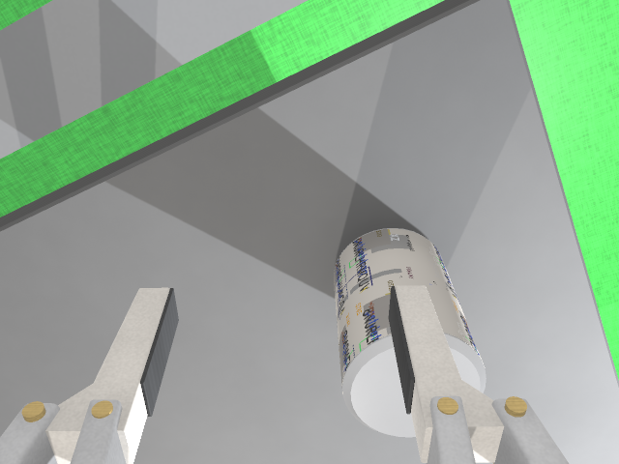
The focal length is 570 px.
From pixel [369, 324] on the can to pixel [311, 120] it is 12.3 centimeters.
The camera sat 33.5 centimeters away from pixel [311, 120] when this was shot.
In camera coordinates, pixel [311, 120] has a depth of 33.5 centimeters.
